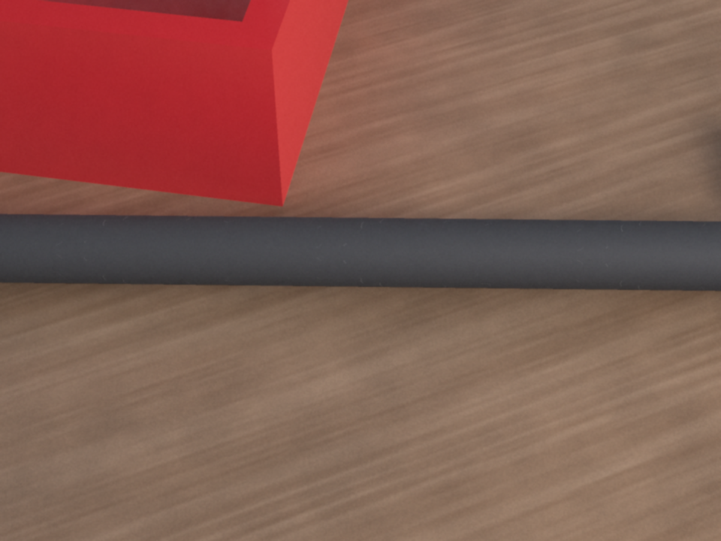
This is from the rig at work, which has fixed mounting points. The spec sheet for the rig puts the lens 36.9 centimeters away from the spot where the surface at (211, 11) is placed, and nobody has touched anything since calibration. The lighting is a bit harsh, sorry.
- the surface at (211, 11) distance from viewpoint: 36.9 centimeters
